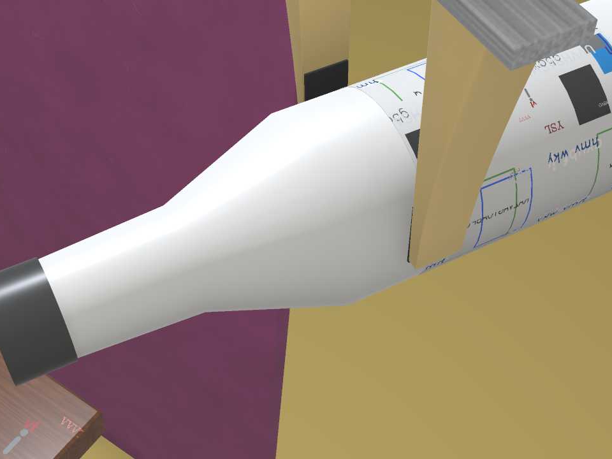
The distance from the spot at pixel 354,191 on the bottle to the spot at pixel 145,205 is 0.61 m.
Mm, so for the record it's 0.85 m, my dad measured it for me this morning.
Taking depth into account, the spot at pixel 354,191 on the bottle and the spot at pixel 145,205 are 0.85 m apart.
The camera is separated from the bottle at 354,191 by 0.36 m.
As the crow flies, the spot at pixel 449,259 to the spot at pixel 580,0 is 2.61 m.
